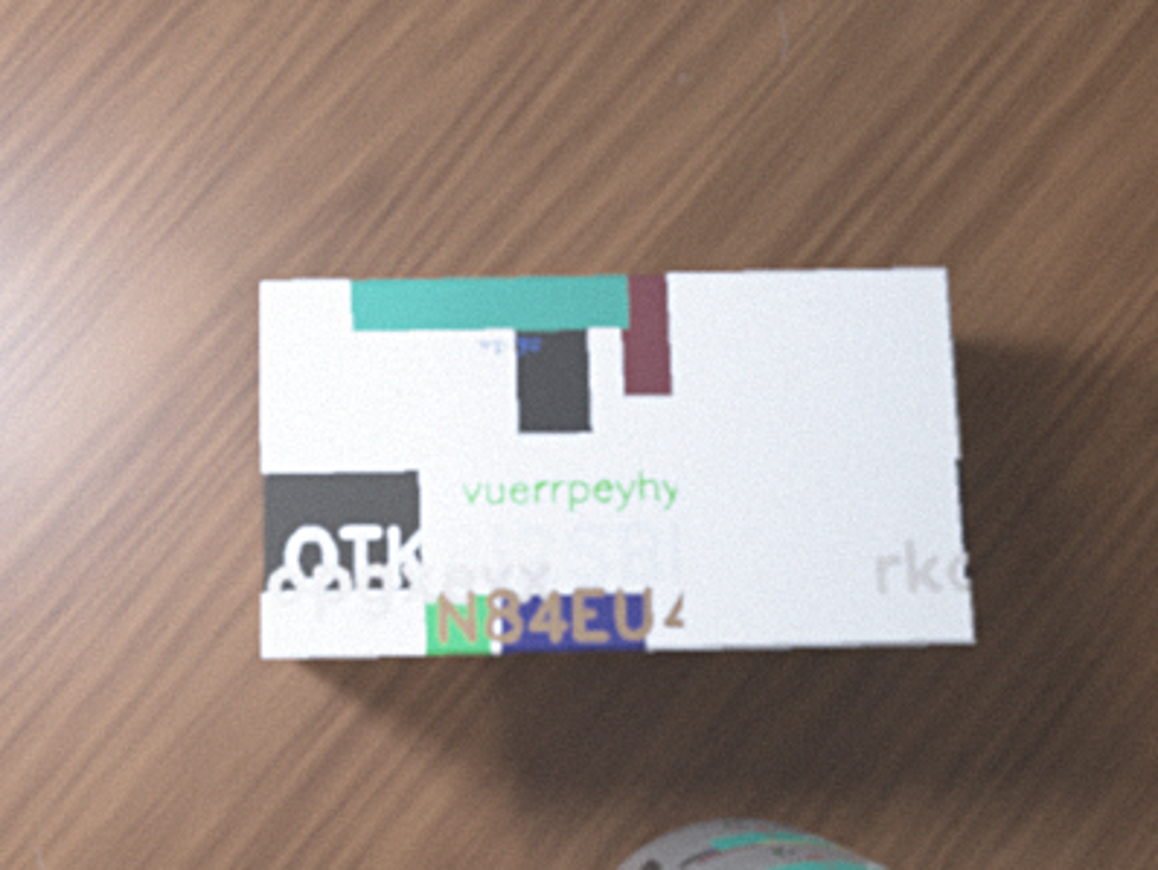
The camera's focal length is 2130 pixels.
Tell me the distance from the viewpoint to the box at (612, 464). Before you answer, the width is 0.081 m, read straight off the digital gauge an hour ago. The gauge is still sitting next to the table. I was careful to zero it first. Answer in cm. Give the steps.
Actual size ~ 8.1 cm (as stated)
Opposite edges: (611, 277), (619, 650)
Size in pixels = sqrt((619 - 611)**2 + (650 - 277)**2) = 373 px
Depth = focal length * actual size / size in pixels = 2130 * 8.1 / 373 = 46.3 cm
